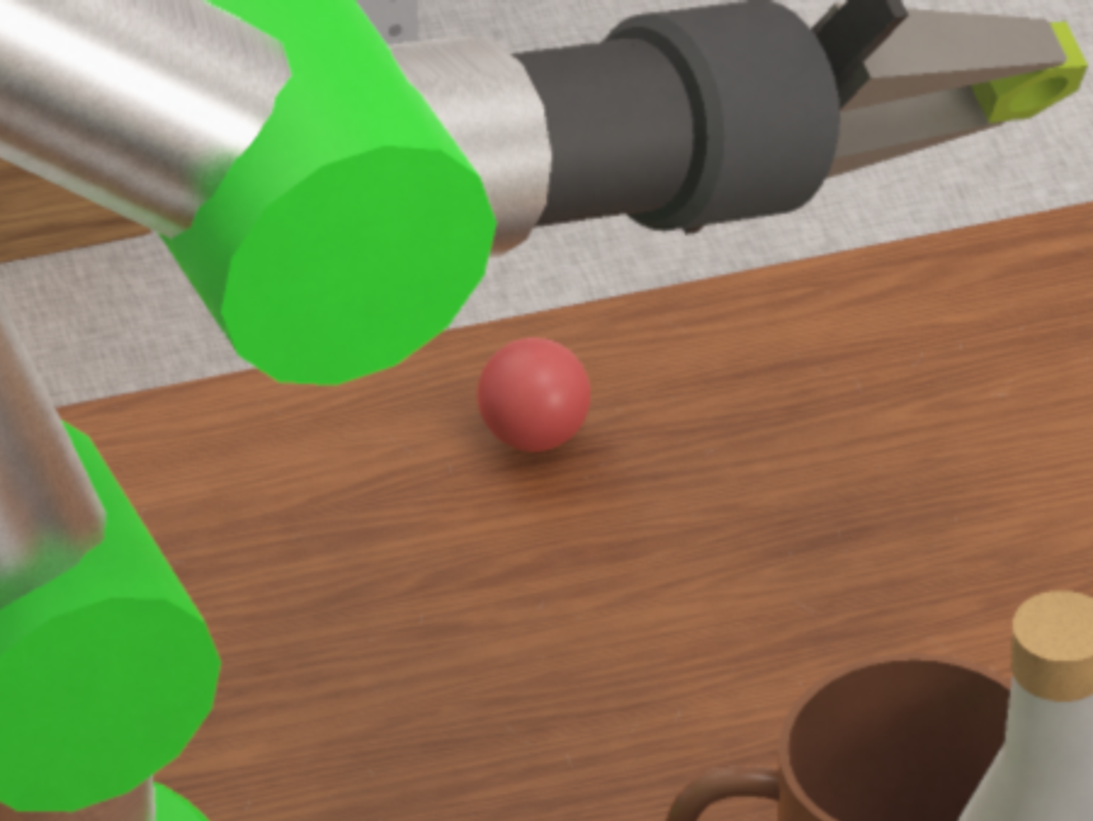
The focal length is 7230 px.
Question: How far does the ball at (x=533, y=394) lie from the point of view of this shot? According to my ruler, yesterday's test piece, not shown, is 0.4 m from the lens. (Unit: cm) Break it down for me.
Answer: Actual size ≈ 3.9 cm
Edge pixels: (494, 434), (573, 355)
Apparent size = sqrt((573 - 494)^2 + (434 - 355)^2) = 112 px
Distance from the camera = focal length * actual size / apparent size = 7230 * 3.9 / 112 = 251.8 cm
